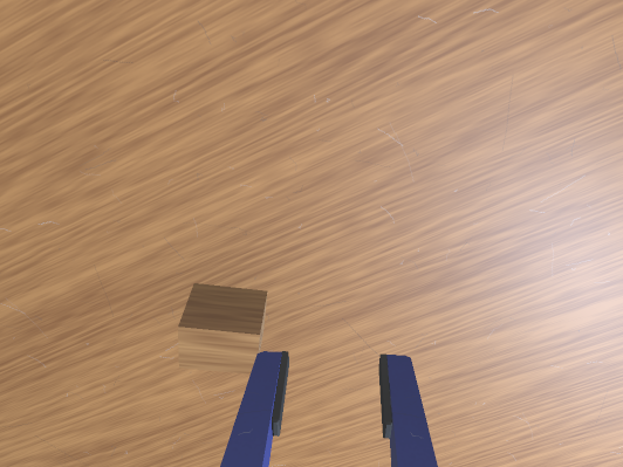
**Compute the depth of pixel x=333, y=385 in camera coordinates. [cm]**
I'd estimate 27.8 cm.

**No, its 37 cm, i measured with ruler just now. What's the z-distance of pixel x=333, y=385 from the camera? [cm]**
I'll go with the given 37 cm.

